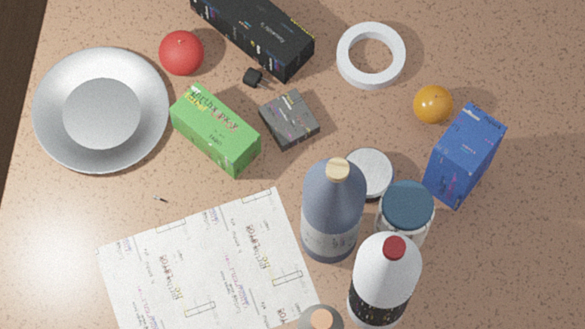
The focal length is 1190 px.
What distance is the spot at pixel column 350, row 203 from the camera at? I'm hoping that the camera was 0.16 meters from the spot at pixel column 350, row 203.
1.6 meters

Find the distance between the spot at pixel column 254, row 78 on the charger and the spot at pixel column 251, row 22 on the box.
0.09 meters

